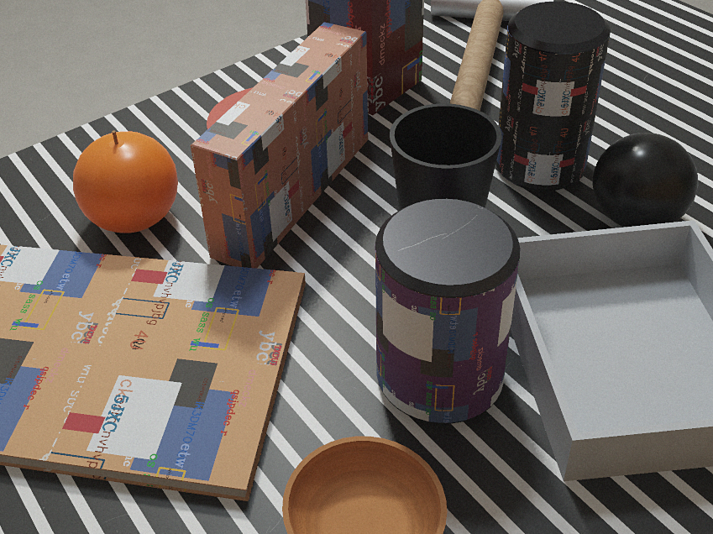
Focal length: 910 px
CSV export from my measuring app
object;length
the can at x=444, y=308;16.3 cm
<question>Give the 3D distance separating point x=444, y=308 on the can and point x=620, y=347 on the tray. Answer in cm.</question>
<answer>around 20.3 cm</answer>
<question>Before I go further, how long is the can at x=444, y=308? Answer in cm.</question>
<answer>16.3 cm</answer>
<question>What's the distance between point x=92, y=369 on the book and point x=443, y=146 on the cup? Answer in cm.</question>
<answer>around 34.5 cm</answer>
